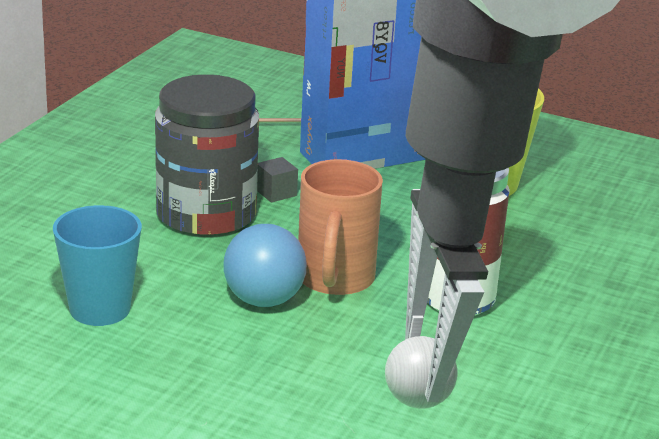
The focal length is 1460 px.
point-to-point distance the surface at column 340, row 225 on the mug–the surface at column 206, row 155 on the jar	5 inches
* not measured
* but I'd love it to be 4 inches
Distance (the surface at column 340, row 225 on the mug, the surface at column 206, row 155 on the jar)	5 inches
